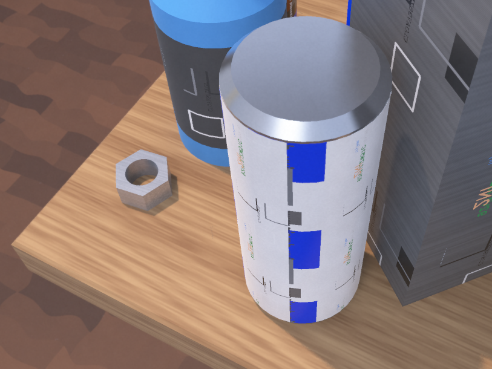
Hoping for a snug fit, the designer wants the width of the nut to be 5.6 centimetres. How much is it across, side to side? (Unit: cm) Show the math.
Depth ≈ 32.2 cm
Endpoints: (116, 182), (170, 178)
Apparent span = sqrt((170 - 116)^2 + (182 - 178)^2) = 54 px
Focal length ≈ 650 px
Physical span = depth * apparent span / focal length = 32.2 * 54 / 650 = 2.7 cm
